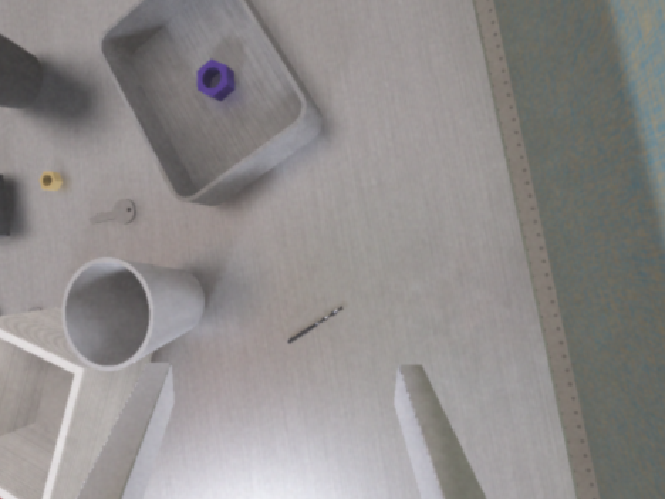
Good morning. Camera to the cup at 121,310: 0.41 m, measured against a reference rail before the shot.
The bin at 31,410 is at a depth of 0.468 m.
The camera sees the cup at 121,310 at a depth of 0.41 m.
